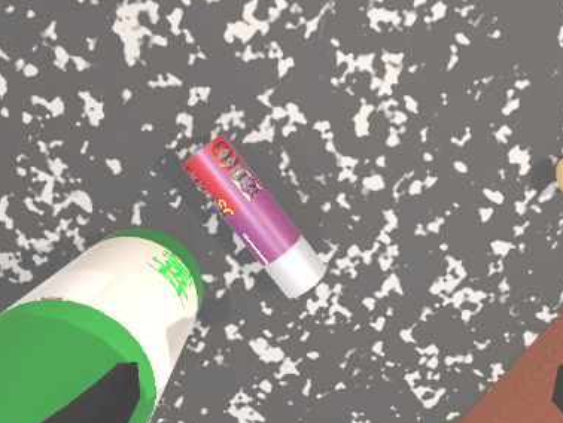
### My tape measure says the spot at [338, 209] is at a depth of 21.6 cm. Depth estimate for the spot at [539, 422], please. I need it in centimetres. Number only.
64.1

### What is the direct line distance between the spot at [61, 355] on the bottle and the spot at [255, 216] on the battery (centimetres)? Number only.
9.3

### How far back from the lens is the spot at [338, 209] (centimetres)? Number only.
21.6

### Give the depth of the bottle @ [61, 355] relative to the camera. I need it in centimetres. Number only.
12.1

